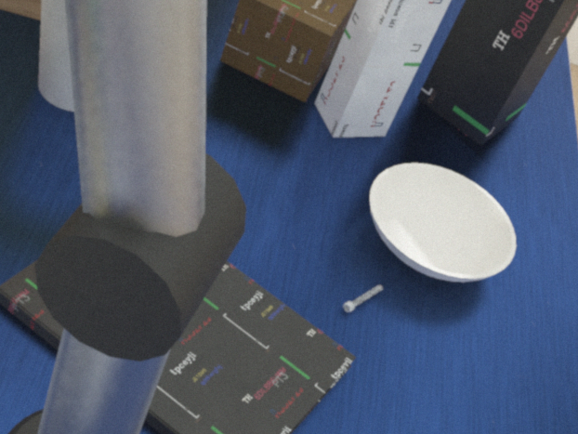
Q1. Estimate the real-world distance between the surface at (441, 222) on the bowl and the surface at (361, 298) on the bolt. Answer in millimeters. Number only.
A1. 110

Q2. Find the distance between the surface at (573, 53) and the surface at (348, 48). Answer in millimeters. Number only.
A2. 1977

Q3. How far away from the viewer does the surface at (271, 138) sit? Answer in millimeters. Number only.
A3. 753

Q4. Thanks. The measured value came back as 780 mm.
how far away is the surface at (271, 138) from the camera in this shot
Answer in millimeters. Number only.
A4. 780

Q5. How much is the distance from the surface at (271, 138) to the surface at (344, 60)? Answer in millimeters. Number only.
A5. 79

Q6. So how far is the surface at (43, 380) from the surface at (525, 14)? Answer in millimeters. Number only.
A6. 444

